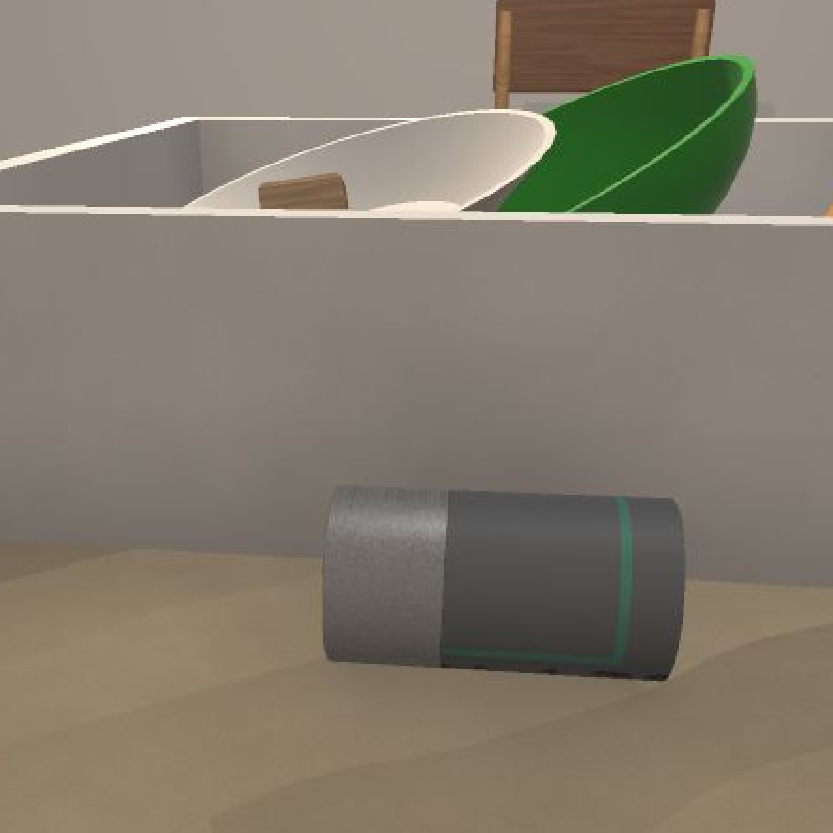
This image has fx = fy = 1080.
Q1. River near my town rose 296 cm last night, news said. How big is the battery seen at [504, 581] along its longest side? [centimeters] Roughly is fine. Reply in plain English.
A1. It's 6 cm long.

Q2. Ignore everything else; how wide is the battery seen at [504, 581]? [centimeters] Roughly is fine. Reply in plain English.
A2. 3 cm wide.

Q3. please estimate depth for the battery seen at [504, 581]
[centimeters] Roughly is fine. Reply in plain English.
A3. I'd estimate 18 cm.

